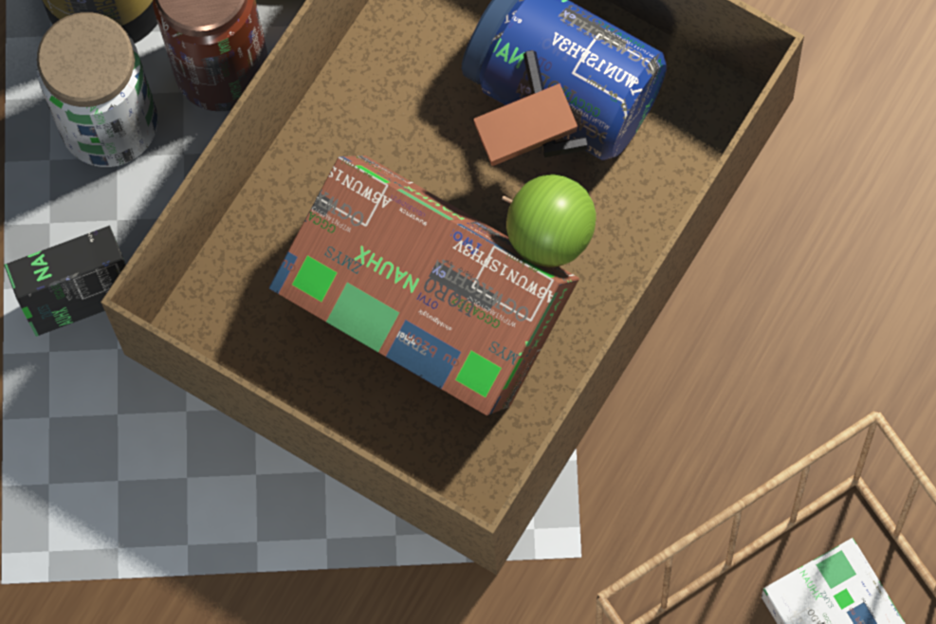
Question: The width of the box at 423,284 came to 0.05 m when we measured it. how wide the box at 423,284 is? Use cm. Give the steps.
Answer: Physical size = 5.0 cm, as given
Answer: 5.0 cm
